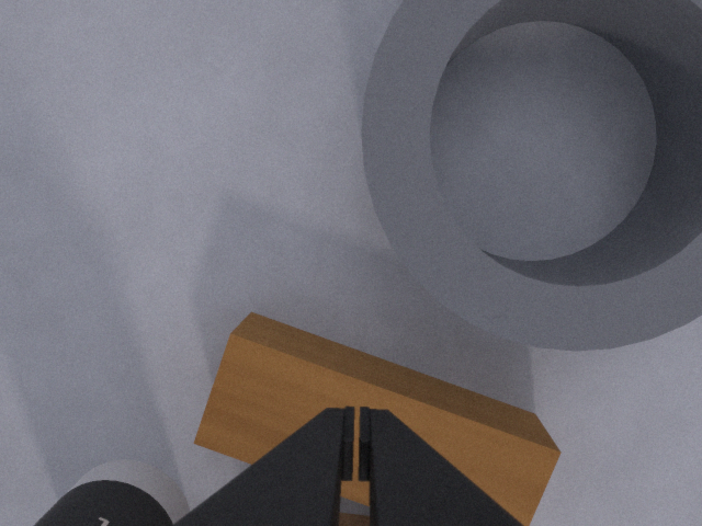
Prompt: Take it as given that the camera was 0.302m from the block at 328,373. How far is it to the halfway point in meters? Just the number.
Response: 0.151

